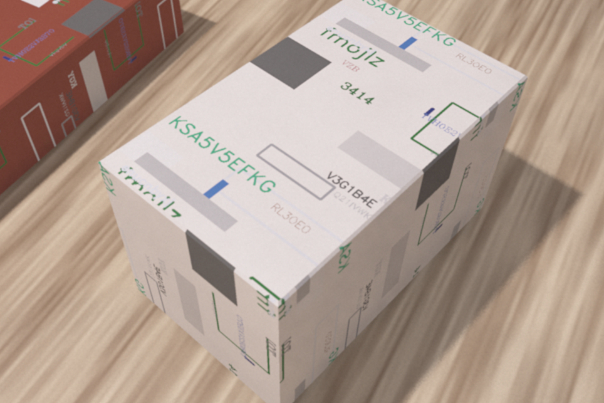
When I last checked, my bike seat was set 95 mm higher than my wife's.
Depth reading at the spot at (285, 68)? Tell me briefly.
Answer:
The spot at (285, 68) sits 222 mm from the camera.
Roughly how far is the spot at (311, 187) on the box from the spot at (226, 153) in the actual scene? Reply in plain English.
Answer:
Straight-line distance, the spot at (311, 187) on the box to the spot at (226, 153): 27 mm.
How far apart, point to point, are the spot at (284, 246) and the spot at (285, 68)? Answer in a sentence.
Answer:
A string stretched from the spot at (284, 246) to the spot at (285, 68) would measure 70 mm.
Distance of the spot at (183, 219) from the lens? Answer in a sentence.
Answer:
The distance between the lens and the spot at (183, 219) is 183 mm.
